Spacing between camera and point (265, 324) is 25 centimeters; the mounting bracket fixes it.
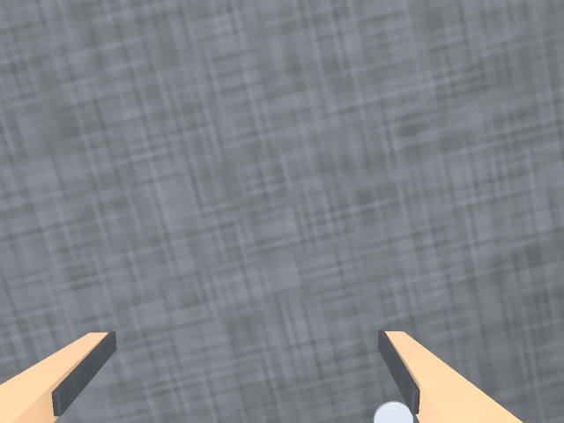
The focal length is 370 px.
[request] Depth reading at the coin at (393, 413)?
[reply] 25.6 centimeters.
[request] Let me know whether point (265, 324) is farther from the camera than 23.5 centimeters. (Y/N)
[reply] Y
